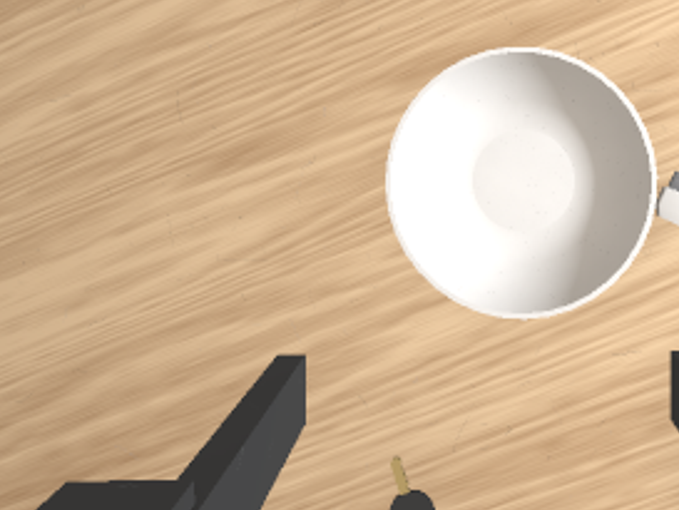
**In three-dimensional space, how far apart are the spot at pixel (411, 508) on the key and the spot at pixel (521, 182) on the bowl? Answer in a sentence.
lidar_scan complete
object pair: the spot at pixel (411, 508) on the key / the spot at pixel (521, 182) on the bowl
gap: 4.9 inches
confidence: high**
In the real scene, the spot at pixel (411, 508) on the key and the spot at pixel (521, 182) on the bowl are separated by 4.9 inches, point to point.

